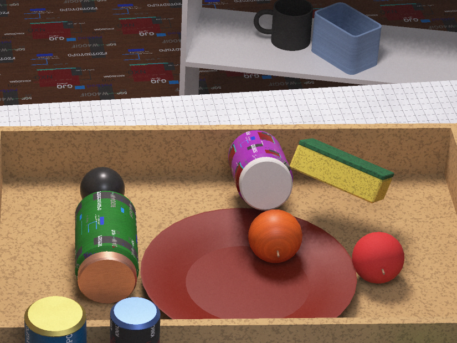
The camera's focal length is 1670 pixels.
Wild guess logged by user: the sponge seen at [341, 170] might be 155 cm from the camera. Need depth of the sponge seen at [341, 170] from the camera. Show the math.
Actual size ≈ 12.0 cm
Edge pixels: (296, 151), (387, 189)
Size in pixels = sqrt((387 - 296)^2 + (189 - 151)^2) = 99 px
Distance from the camera = focal length * actual size / size in pixels = 1670 * 12.0 / 99 = 202.4 cm
